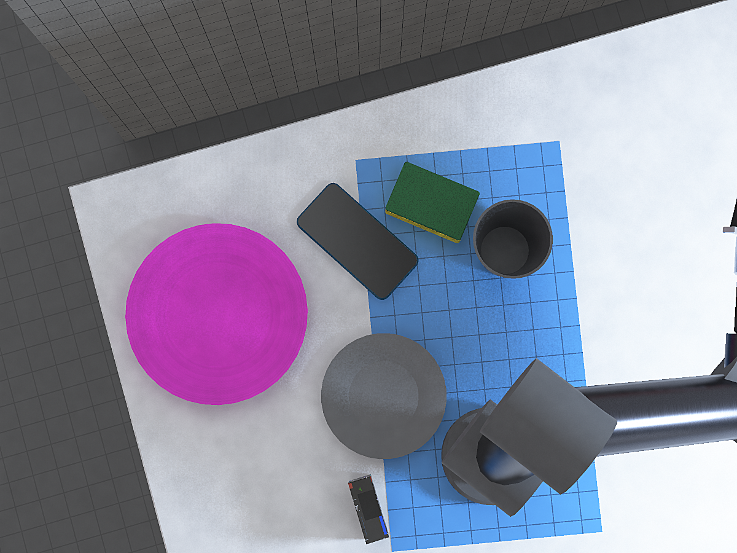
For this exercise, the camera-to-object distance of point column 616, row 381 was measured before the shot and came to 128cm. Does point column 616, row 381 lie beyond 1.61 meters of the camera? No
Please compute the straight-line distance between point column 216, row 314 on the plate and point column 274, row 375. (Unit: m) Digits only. 0.08
